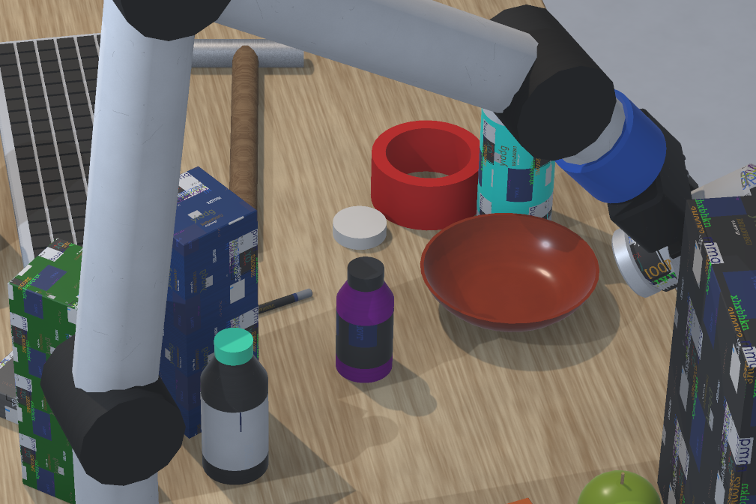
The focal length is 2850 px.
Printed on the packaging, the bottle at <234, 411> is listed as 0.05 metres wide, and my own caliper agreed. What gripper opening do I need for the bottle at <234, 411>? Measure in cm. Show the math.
Actual span: about 5.0 cm (as stated)
No estimate is needed, so the answer is 5.0 cm.
